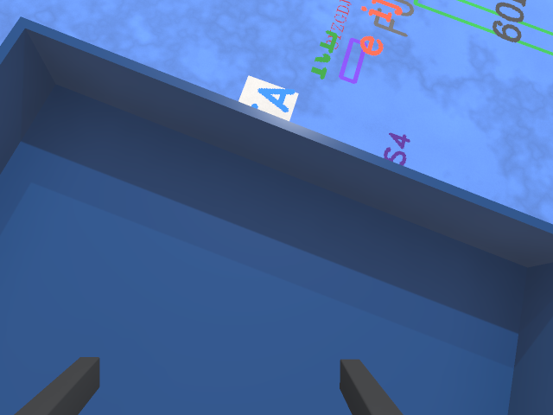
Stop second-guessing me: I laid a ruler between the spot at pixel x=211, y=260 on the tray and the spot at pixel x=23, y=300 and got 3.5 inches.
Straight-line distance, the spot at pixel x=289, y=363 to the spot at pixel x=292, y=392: 0.5 inches.
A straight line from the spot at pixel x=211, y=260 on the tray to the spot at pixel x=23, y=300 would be 3.5 inches long.
